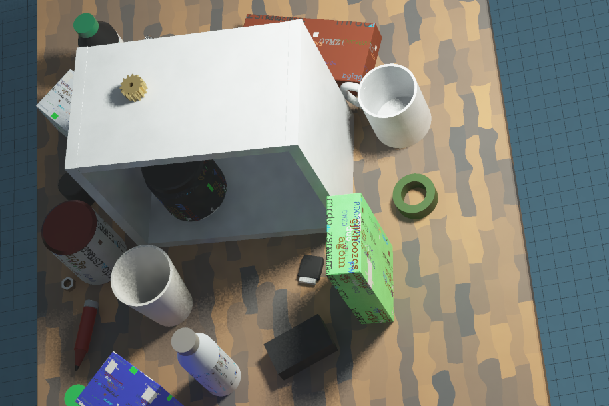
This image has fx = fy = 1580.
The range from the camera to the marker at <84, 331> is 2m.
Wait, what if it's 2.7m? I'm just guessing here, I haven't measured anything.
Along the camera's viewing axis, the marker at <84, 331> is 2m out.
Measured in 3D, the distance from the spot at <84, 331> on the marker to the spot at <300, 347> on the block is 0.3m.
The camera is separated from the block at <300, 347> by 1.9m.
